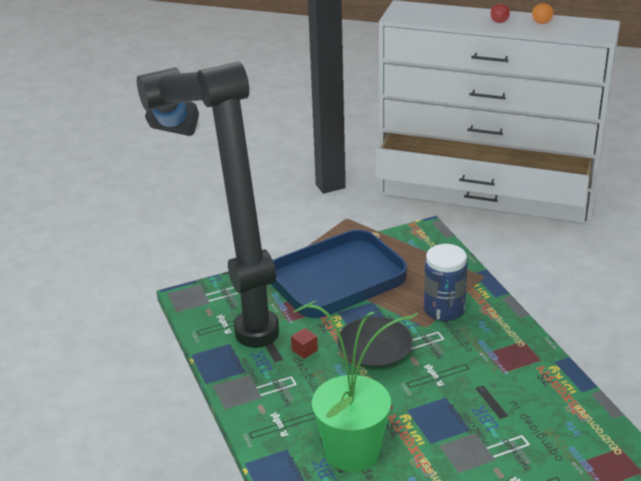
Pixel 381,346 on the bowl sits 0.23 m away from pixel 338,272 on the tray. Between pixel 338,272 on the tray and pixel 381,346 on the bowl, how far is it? 0.23 m
